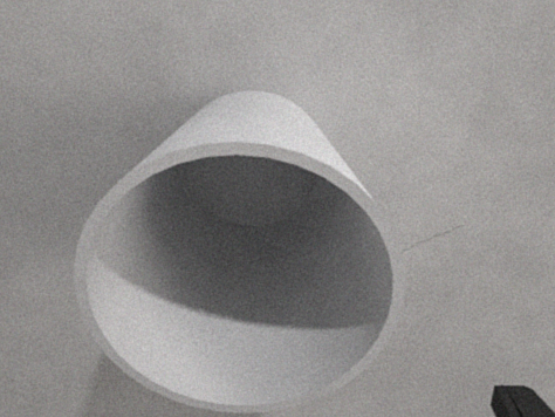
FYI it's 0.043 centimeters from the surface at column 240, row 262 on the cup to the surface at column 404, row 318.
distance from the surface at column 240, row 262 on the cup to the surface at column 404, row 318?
About 8.9 centimeters, going by the photo. Is 0.043 centimeters a typo?

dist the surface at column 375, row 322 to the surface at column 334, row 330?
1.9 centimeters

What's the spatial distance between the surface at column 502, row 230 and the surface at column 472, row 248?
1.4 centimeters

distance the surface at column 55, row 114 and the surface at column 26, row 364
12.9 centimeters

